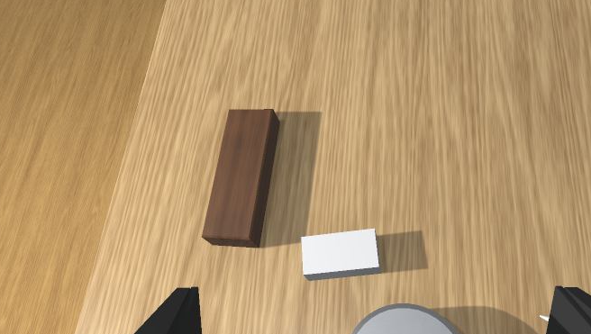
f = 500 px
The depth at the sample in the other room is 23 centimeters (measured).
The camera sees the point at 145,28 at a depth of 166.2 centimeters.
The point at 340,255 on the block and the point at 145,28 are 148 centimeters apart.
